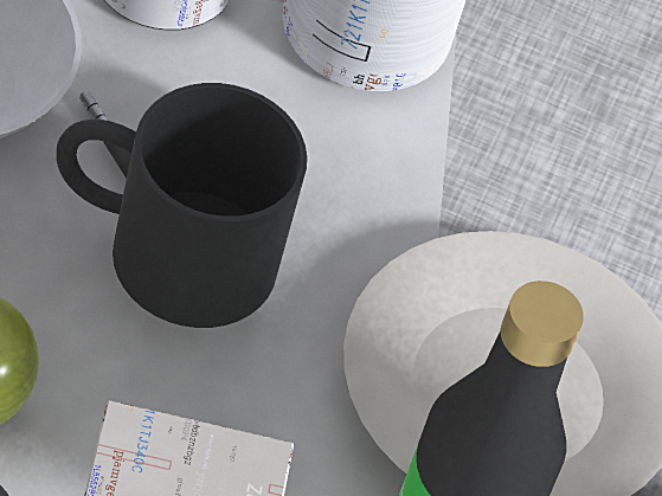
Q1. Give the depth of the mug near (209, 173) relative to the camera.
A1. 5.2 ft

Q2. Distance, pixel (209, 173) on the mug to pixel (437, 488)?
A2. 0.9 ft

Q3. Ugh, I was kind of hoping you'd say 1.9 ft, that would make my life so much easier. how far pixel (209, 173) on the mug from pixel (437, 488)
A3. 0.9 ft

